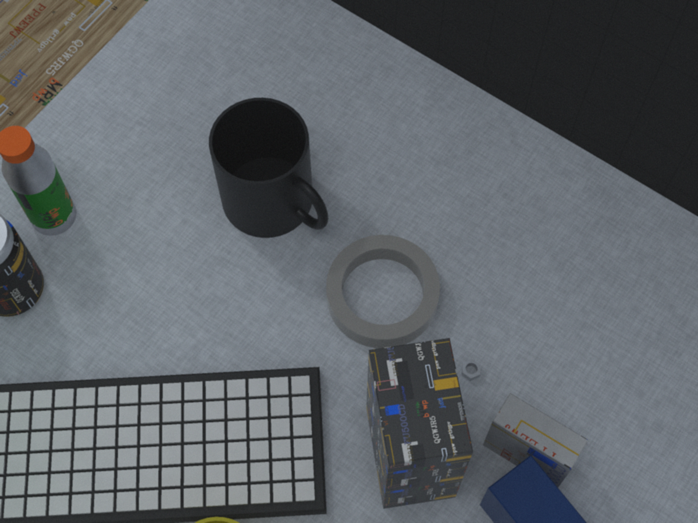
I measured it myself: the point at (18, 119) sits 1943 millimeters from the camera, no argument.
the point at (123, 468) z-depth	843 millimeters.
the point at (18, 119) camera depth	1943 millimeters.
